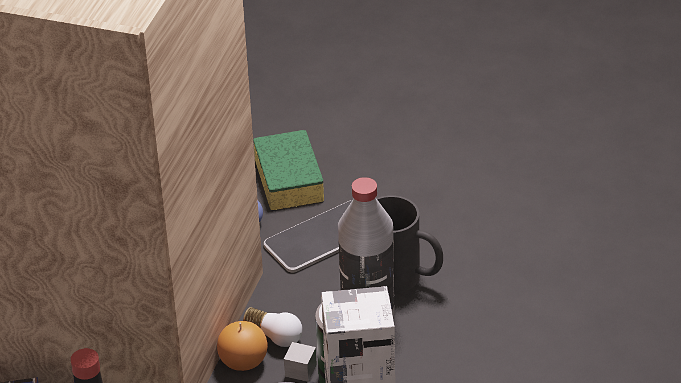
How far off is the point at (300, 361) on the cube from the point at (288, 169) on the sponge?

~0.35 m

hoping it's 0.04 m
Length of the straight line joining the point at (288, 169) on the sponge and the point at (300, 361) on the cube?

About 0.35 m apart.

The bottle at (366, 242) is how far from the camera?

That's 2.41 m.

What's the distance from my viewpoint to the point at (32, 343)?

Approximately 2.38 m.

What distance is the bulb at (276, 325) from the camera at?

Close to 2.46 m.

